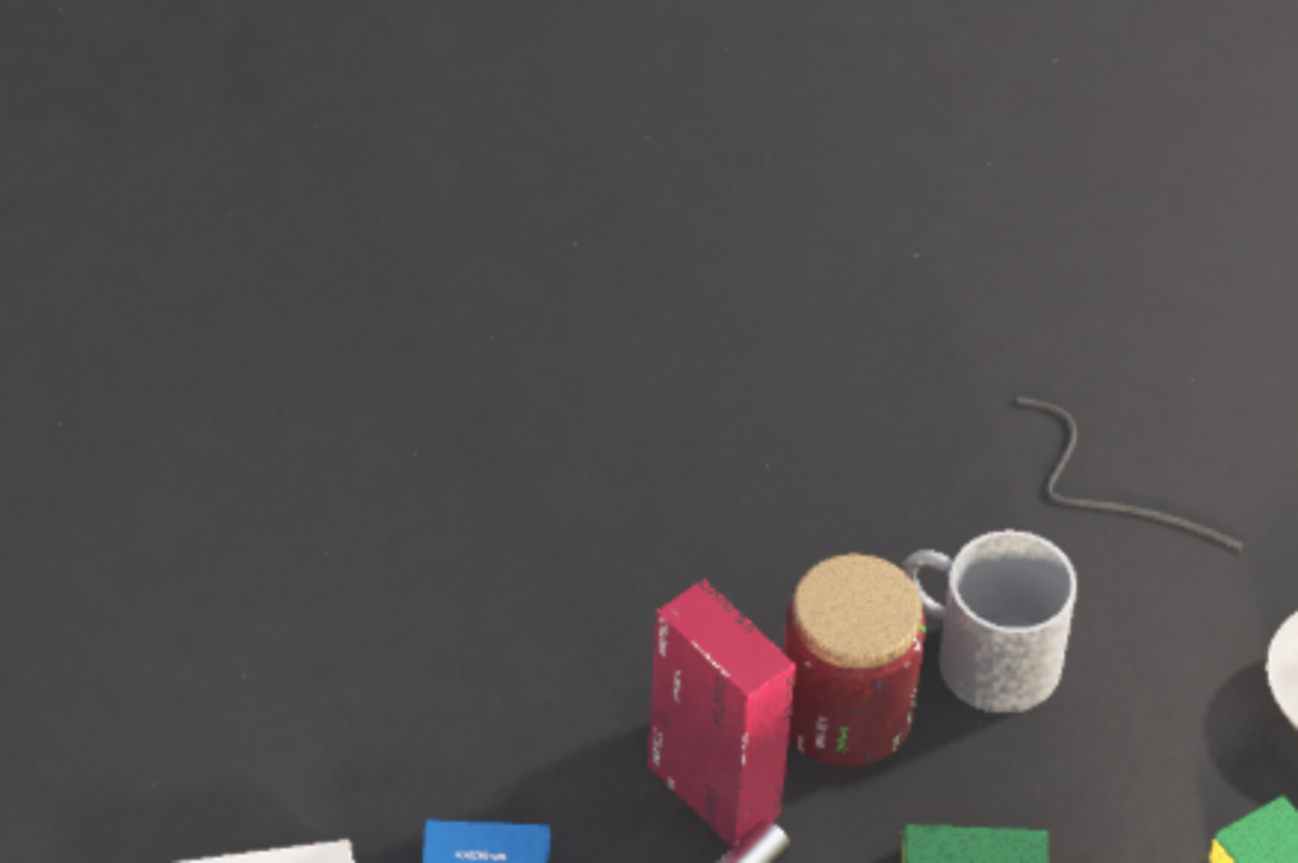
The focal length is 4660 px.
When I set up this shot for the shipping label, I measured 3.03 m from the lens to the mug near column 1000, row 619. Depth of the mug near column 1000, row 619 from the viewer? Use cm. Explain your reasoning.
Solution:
Depth ≈ 303.0 cm (from the question)
Answer: 303.0 cm
